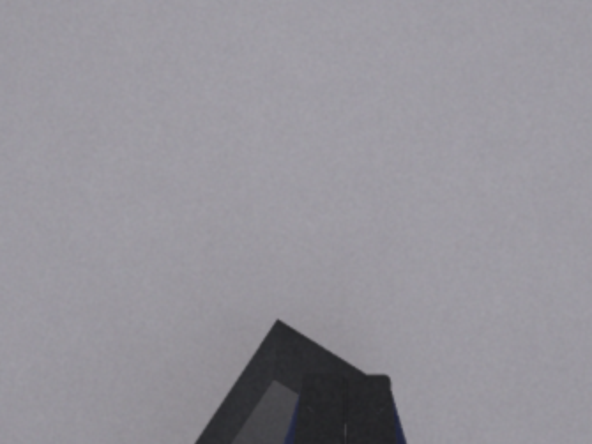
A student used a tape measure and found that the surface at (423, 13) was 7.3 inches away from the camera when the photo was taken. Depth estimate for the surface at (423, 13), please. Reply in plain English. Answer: The z-distance from the camera to the surface at (423, 13) is 7.3 inches.
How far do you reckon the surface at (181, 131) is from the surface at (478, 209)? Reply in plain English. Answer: A string stretched from the surface at (181, 131) to the surface at (478, 209) would measure 2.3 inches.
